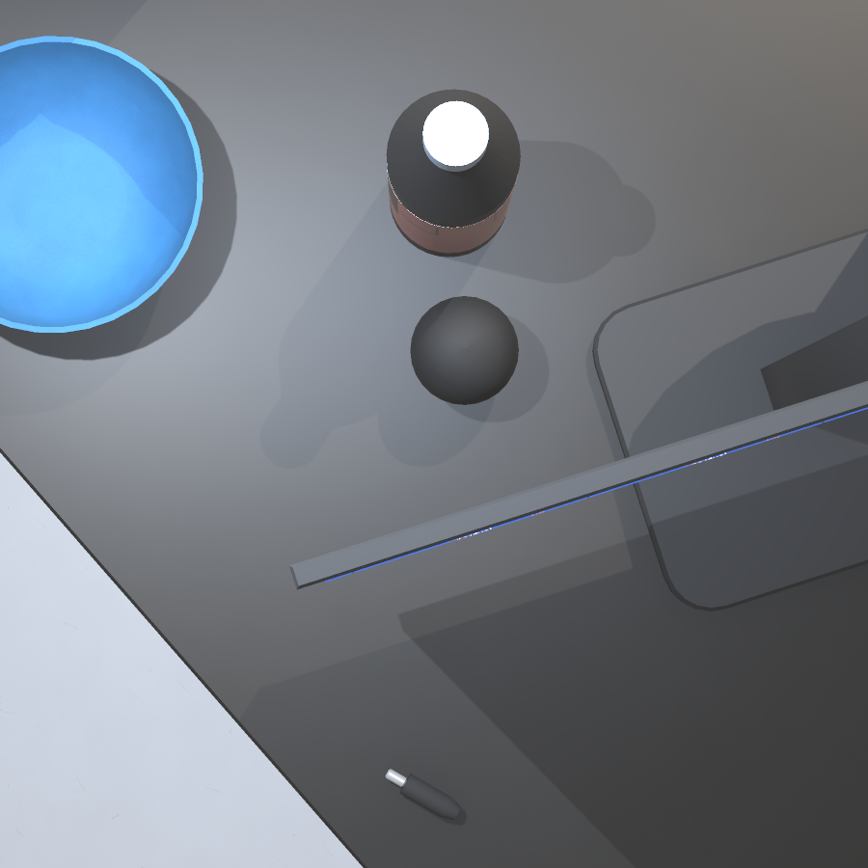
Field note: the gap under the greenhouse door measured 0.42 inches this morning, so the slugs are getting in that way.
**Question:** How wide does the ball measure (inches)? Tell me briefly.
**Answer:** Width-wise, the ball comes in at 2.2 inches.

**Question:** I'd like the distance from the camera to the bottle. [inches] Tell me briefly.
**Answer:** The depth of the bottle is 34.7 inches.

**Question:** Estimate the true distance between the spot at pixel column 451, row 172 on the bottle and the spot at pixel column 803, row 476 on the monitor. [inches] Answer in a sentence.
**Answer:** The vector from the spot at pixel column 451, row 172 on the bottle to the spot at pixel column 803, row 476 on the monitor has a length of 10.6 inches.

